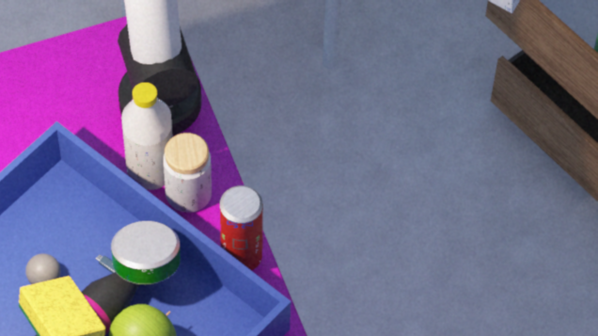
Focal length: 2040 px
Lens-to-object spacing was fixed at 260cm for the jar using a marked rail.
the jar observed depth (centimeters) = 260
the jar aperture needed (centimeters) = 6
